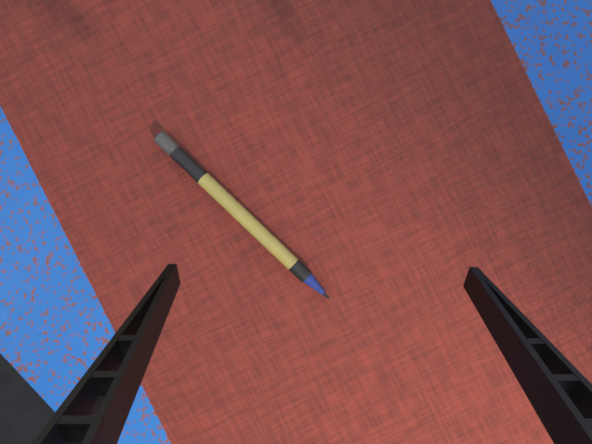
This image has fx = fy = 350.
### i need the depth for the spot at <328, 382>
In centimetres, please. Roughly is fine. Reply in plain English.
Close to 22 centimetres.

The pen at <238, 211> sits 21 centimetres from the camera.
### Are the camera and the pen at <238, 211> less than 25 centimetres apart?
Yes

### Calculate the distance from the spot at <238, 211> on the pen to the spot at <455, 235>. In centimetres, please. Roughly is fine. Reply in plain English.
Straight line: 13 centimetres.

